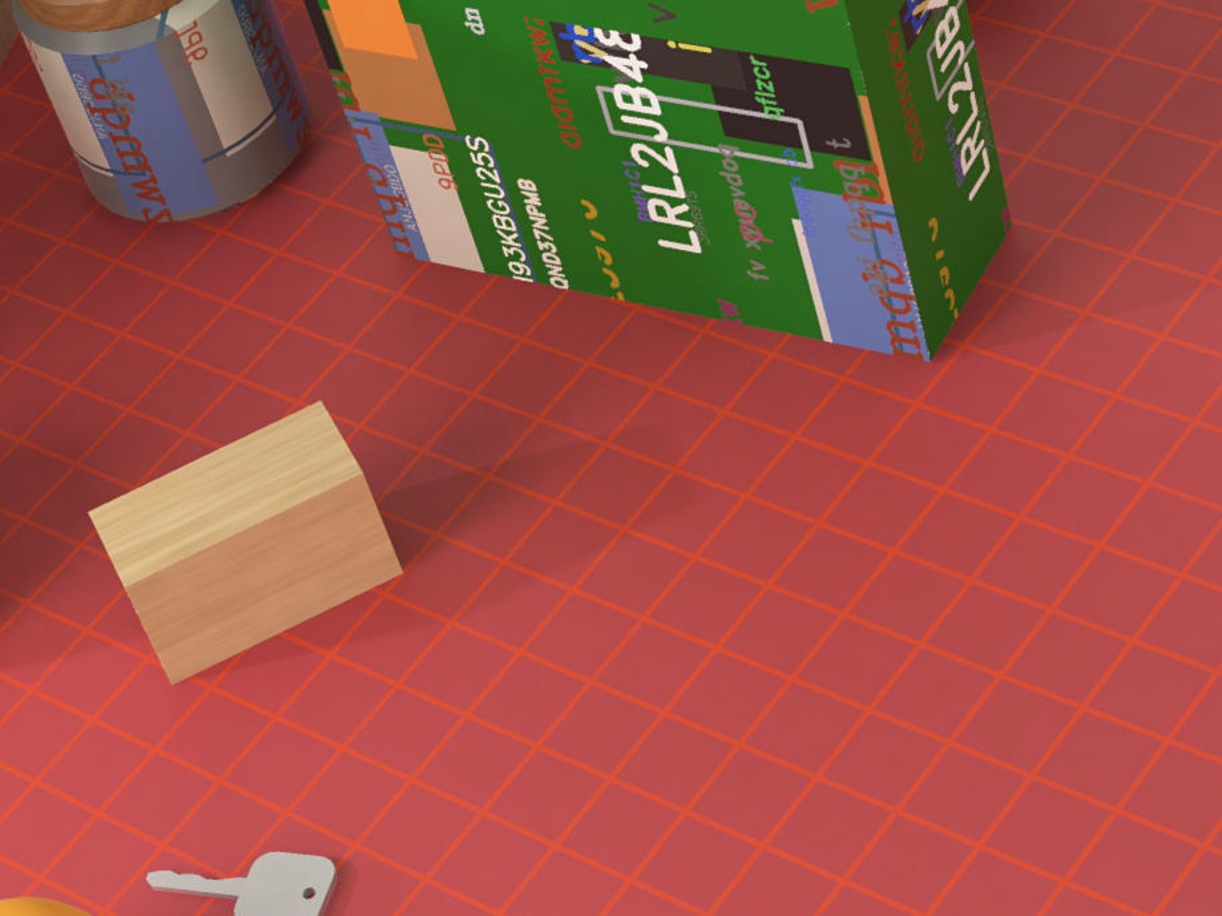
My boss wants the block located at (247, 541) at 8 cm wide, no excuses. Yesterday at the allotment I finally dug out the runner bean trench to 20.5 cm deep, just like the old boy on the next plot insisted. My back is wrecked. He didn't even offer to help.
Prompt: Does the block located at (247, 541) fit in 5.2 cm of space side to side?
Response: no

